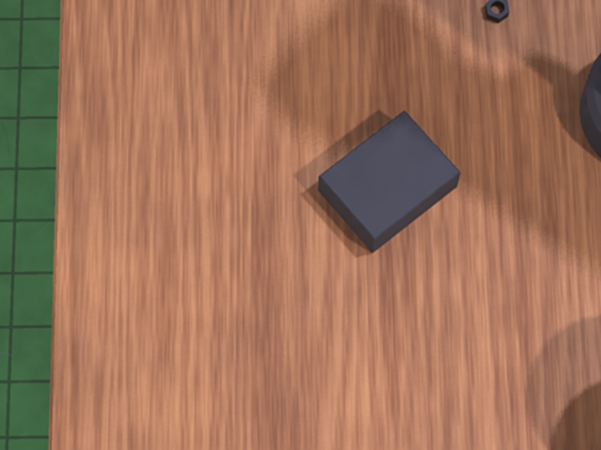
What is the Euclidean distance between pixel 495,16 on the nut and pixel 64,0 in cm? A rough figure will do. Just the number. 25
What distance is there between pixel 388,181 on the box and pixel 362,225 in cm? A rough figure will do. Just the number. 3
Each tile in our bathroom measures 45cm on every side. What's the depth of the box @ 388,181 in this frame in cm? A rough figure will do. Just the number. 106
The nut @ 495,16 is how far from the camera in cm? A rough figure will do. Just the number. 112
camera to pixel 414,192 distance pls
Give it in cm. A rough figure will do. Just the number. 106
